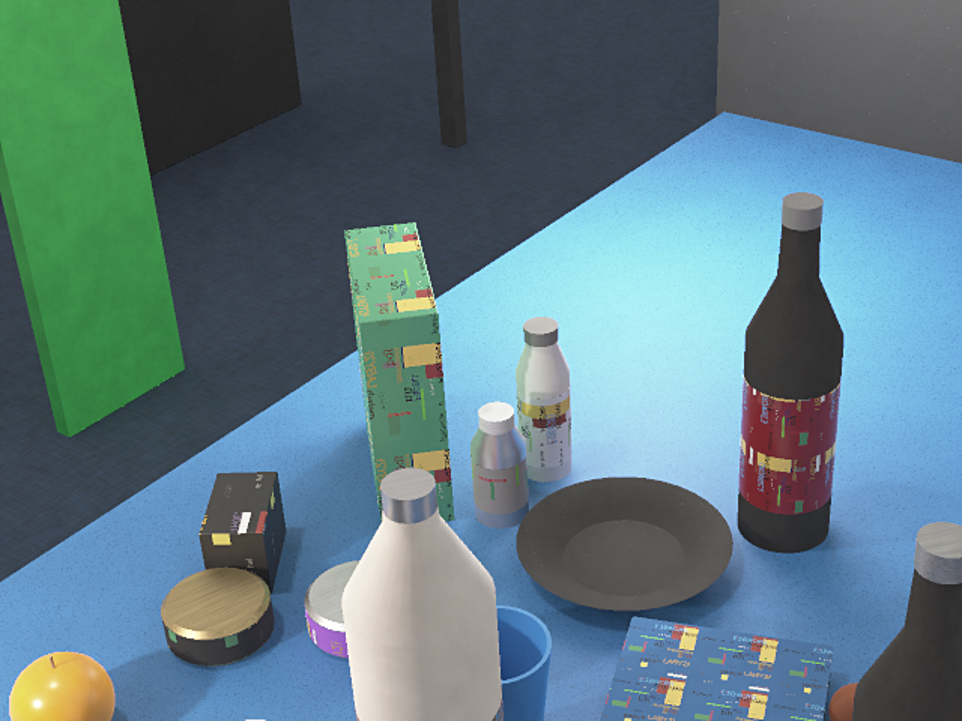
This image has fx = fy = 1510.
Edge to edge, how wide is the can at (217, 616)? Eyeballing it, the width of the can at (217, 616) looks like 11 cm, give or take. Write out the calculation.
Depth ≈ 116.6 cm
Edge pixels: (165, 627), (271, 606)
Apparent size = √((271 - 165)² + (627 - 606)²) = 108 px
Real size = depth × apparent size / focal length = 116.6 × 108 / 1510 = 8.3 cm
